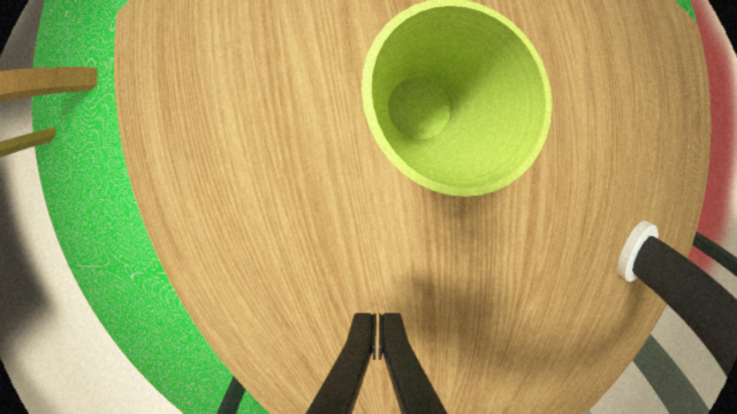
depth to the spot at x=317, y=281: 21.4 cm.
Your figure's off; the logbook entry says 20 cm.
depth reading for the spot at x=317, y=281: 20 cm.
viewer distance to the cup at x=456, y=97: 13.5 cm.
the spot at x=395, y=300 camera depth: 20.6 cm.
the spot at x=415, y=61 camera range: 11.1 cm.
